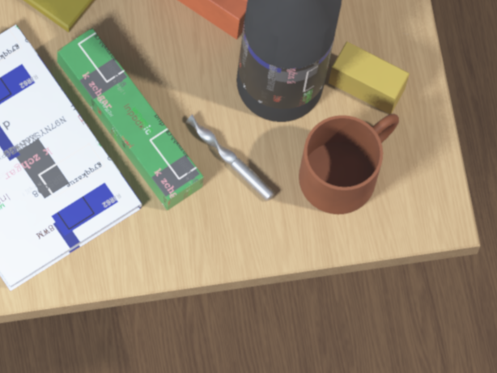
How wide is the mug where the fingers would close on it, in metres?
0.08
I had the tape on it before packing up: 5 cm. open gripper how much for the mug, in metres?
0.05
